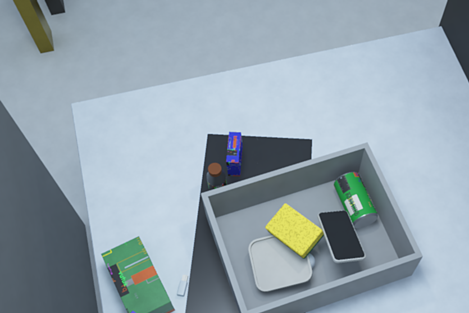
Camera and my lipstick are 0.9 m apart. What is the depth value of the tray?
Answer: About 1.4 m
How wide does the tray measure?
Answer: About 0.1 m
